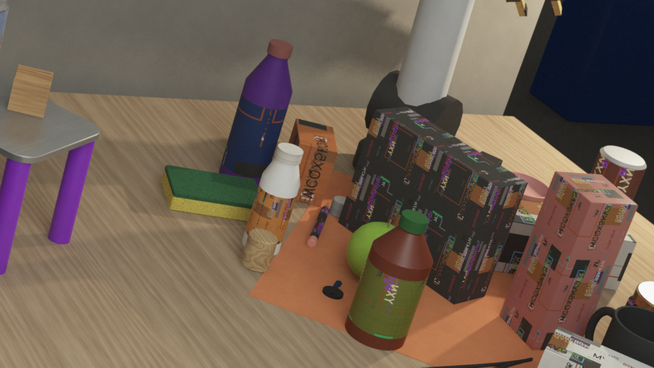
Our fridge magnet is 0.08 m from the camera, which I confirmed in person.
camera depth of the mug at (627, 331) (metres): 1.63
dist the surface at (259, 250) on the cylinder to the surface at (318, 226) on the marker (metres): 0.16
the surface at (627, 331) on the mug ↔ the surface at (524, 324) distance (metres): 0.16
